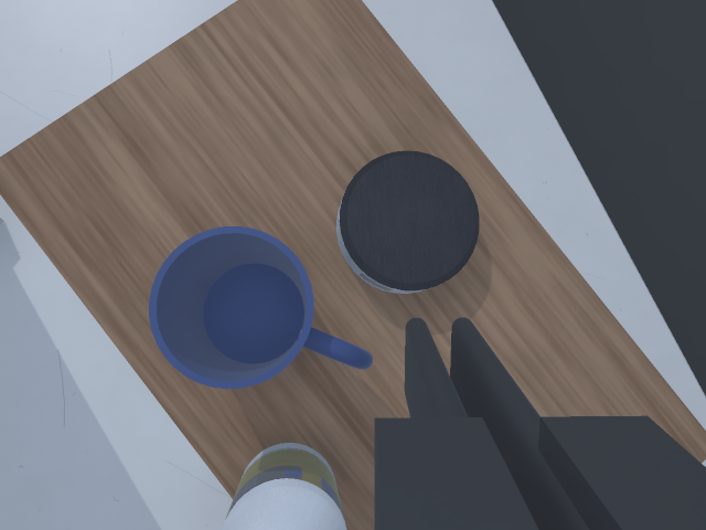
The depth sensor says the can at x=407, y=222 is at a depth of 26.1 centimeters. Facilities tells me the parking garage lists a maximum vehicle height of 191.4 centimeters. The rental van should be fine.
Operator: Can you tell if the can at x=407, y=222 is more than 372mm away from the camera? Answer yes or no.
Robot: no
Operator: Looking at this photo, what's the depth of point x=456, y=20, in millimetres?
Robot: 307
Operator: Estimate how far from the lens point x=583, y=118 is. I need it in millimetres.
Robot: 647
